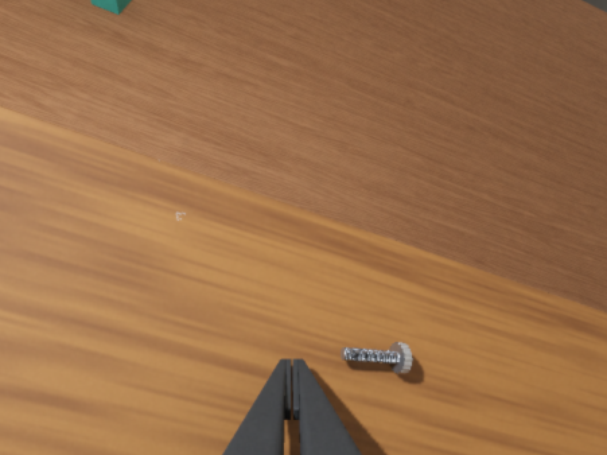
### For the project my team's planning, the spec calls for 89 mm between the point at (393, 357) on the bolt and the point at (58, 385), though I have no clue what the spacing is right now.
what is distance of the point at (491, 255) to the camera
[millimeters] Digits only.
1537

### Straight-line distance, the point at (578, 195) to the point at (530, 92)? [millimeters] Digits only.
857

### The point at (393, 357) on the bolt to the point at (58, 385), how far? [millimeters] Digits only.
118

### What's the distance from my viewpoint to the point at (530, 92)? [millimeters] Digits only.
2388

